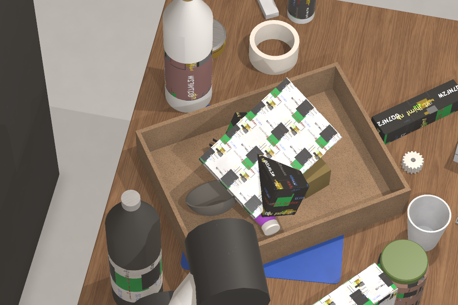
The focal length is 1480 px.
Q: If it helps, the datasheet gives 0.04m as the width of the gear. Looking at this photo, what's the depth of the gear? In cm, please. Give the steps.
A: True size ≈ 4.0 cm (given)
Edges: (402, 159), (423, 165)
Apparent size = sqrt((423 - 402)^2 + (165 - 159)^2) = 22 px
Distance from the camera = focal length * true size / apparent size = 1480 * 4.0 / 22 = 269.1 cm
